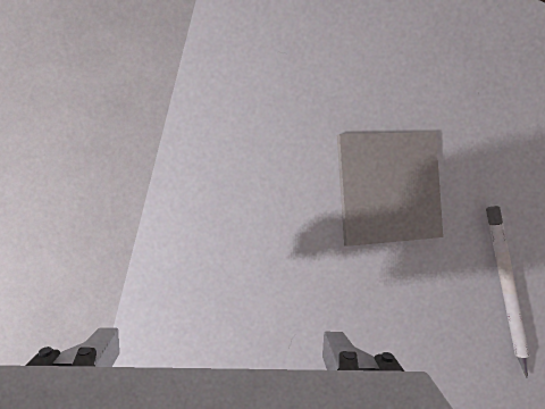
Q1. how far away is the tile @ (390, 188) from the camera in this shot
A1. about 0.28m

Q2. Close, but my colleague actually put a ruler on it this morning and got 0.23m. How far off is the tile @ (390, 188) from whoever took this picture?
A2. 0.23m

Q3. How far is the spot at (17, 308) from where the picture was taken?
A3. about 0.17m

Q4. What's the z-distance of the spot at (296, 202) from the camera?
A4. about 0.22m

